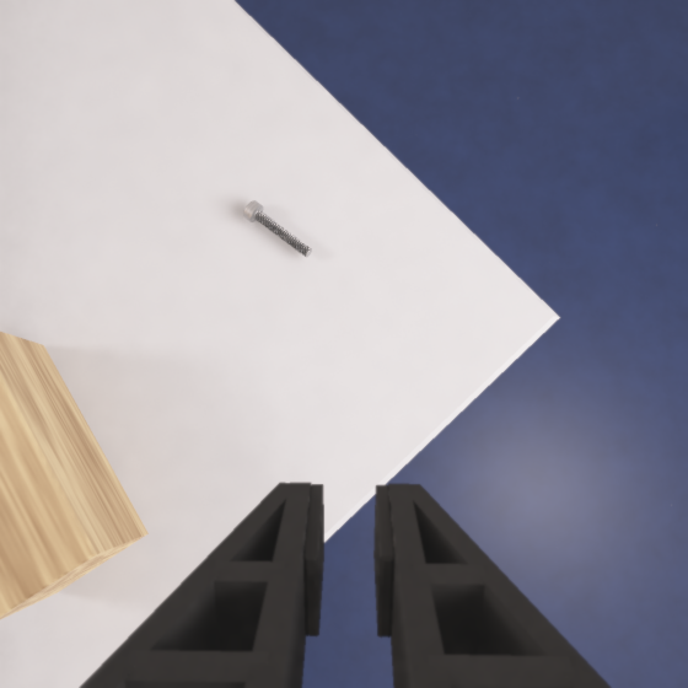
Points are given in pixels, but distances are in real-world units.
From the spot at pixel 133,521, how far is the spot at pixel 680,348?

Looks like 114 cm.

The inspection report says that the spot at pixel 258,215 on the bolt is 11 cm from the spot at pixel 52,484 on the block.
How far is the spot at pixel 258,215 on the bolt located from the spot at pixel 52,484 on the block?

11 cm

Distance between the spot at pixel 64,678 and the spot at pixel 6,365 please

I get 10.4 cm.

